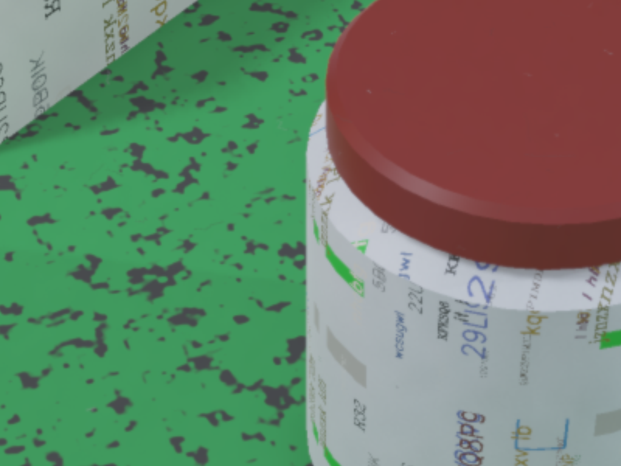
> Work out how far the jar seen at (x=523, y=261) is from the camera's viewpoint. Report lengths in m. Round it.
0.41 metres
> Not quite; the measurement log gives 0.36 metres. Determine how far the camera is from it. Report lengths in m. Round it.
0.36 metres
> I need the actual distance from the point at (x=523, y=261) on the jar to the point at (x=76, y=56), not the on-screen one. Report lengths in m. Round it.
0.19 metres
